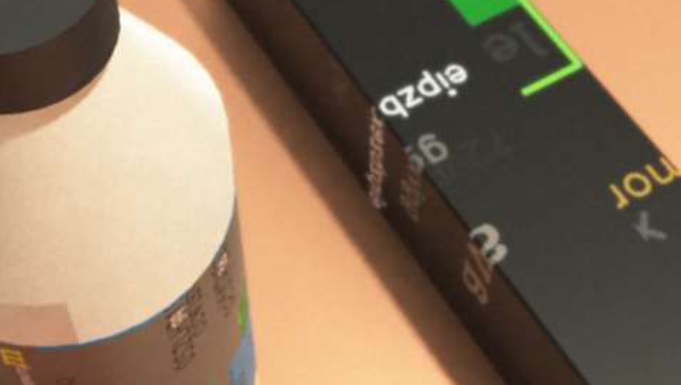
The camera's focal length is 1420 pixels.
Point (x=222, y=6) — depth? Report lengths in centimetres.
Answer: about 37 cm
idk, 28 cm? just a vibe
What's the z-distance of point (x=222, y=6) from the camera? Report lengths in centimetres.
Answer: about 37 cm
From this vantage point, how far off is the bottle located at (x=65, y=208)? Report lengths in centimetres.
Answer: about 20.7 cm
